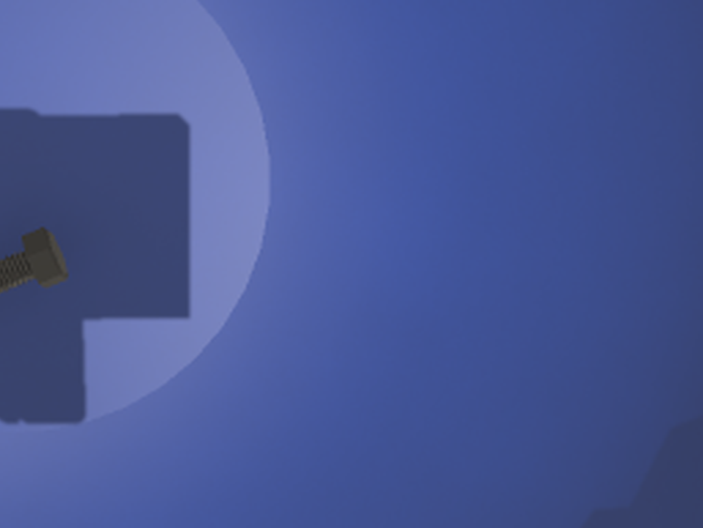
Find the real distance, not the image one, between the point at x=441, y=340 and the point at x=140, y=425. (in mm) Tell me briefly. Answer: 49 millimeters or so.
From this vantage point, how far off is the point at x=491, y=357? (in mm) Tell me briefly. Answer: 217 millimeters.
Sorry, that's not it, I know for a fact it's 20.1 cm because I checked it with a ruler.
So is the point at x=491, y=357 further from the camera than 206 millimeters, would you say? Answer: Nope.
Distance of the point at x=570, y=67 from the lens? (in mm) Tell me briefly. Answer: 185 millimeters from the camera.
